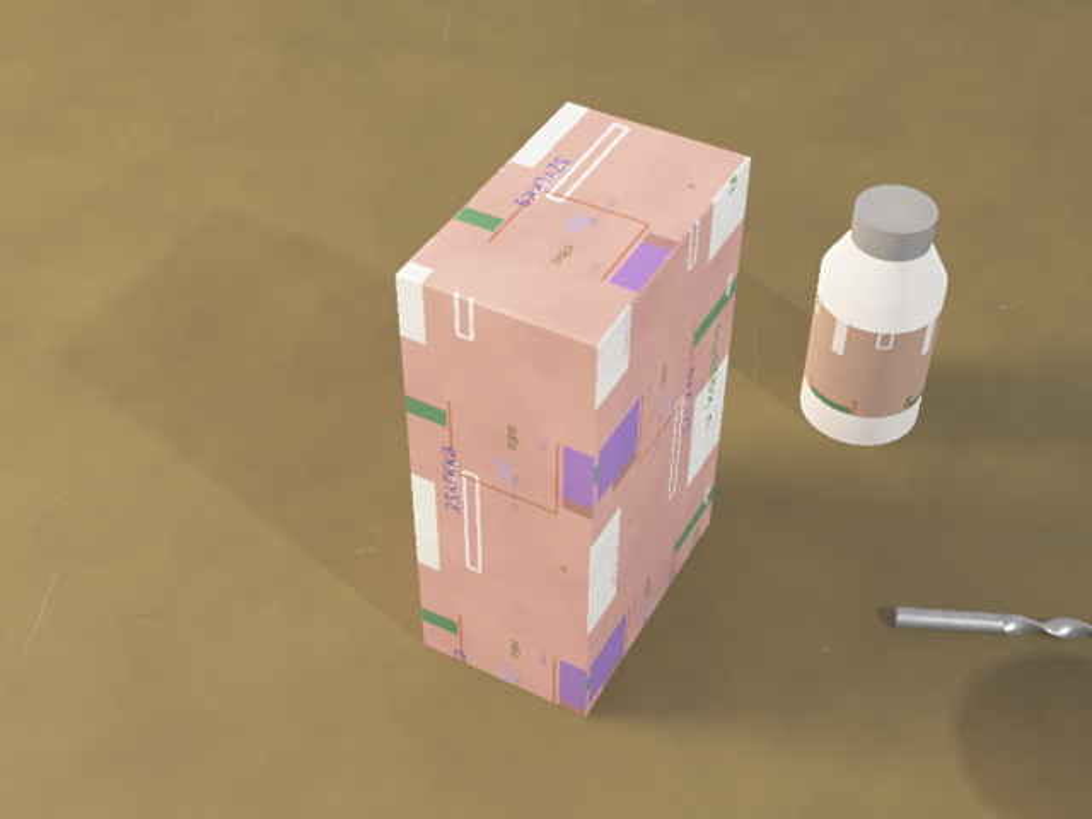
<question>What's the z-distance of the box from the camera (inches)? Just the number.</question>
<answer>17</answer>
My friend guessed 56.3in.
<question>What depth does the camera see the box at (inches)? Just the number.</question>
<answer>17</answer>
